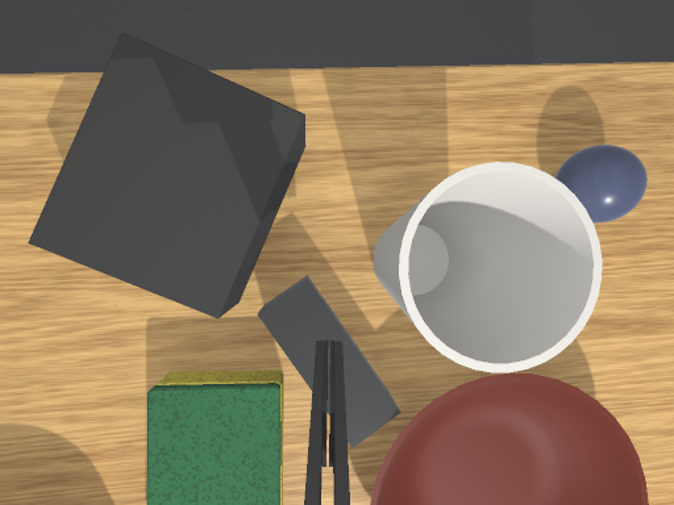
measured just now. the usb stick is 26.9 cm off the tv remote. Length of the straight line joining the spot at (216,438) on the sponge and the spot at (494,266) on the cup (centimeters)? Somewhere around 15.9 cm.
